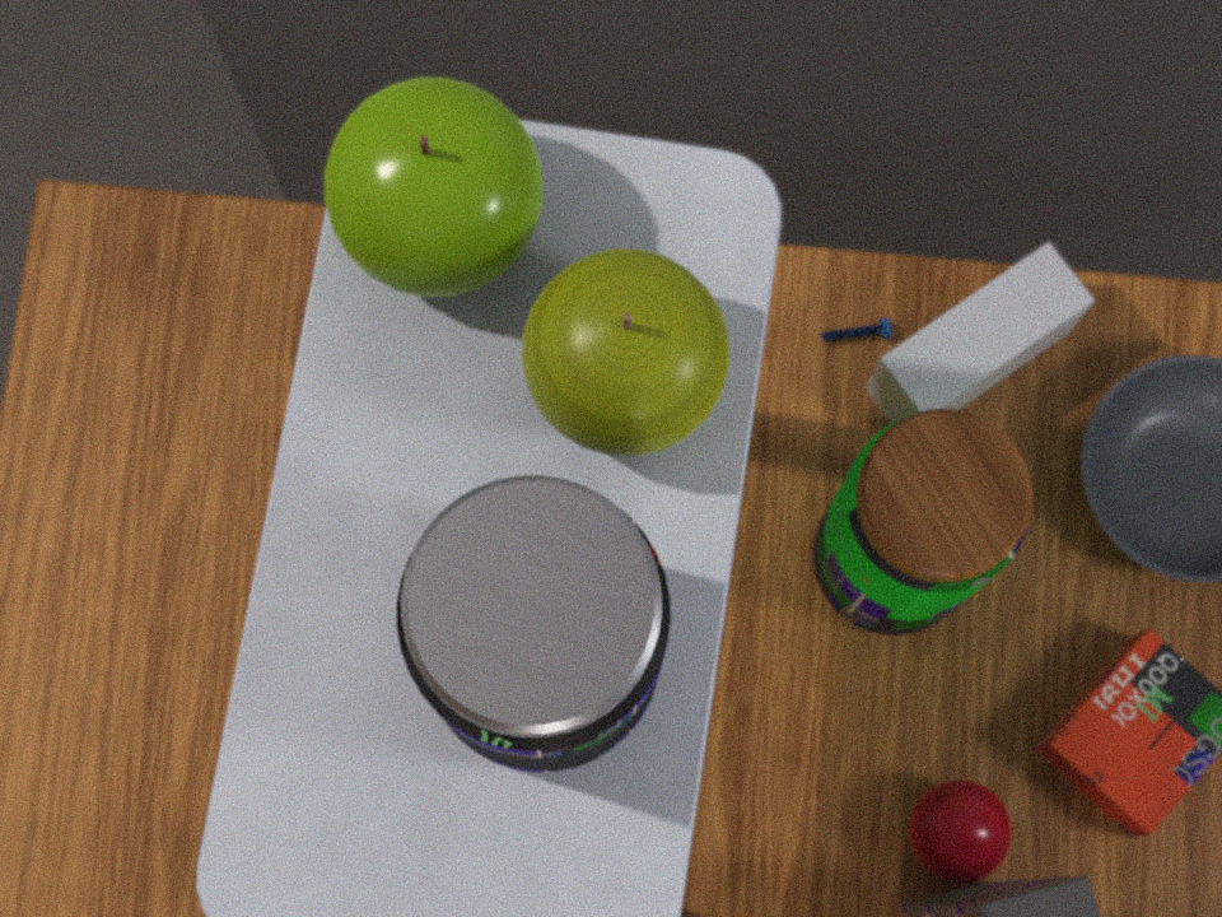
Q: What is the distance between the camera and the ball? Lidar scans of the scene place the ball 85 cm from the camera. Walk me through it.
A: Depth ~ 85.0 cm, as given
No estimate is needed, so the answer is 85.0 cm.
